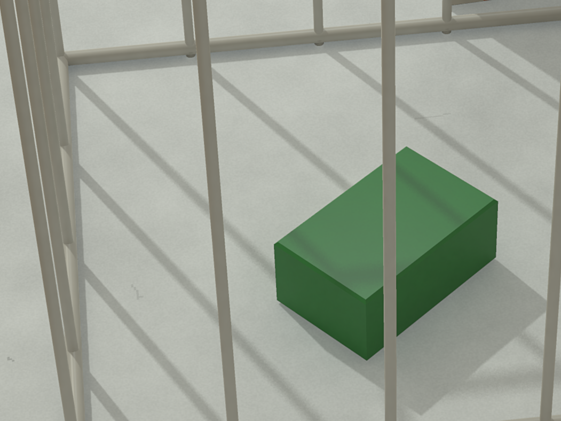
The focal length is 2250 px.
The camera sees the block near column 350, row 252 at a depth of 67.9 centimetres.
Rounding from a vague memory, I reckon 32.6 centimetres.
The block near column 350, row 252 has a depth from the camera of 67.9 centimetres.
